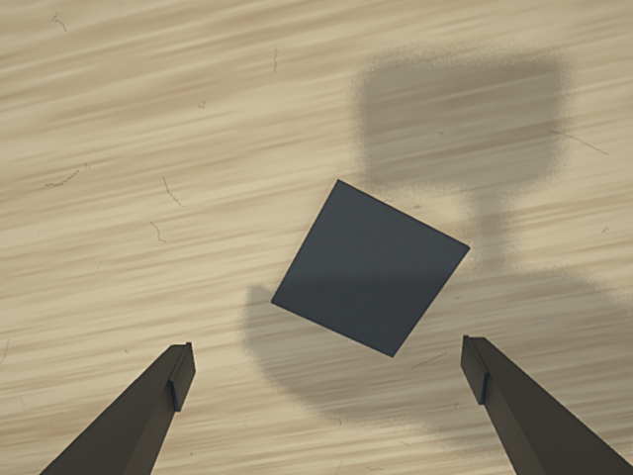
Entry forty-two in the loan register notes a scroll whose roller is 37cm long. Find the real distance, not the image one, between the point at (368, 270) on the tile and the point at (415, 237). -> Close to 2.2cm.
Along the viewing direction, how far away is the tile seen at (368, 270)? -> Around 17.4cm.
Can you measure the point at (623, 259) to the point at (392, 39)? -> My estimate is 12.2cm.
